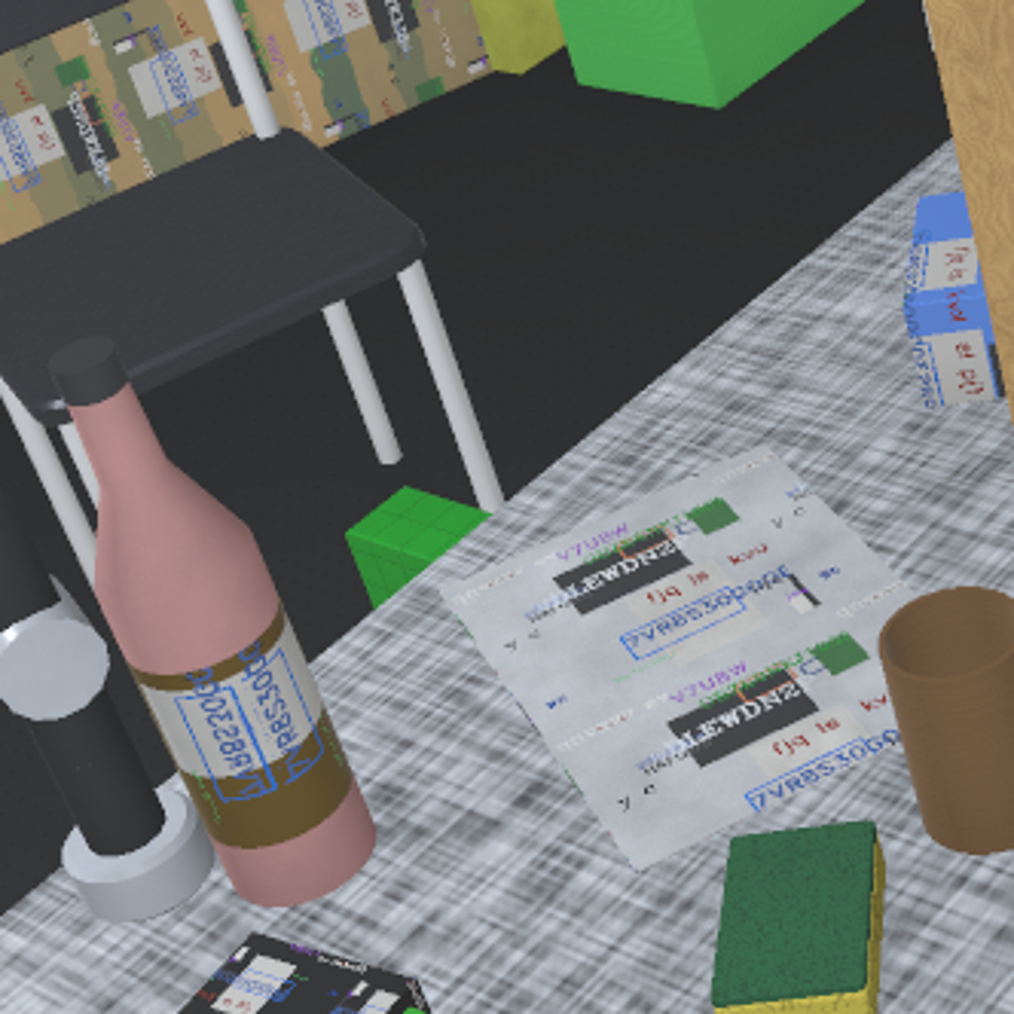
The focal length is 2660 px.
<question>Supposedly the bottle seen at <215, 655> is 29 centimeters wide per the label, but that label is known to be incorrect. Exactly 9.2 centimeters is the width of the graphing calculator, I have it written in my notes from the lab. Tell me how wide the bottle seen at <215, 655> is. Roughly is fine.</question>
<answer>Close to 7 centimeters.</answer>
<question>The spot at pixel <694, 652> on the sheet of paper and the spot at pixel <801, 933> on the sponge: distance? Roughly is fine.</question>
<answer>roughly 27 centimeters</answer>
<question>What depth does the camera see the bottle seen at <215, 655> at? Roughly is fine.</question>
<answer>123 centimeters.</answer>
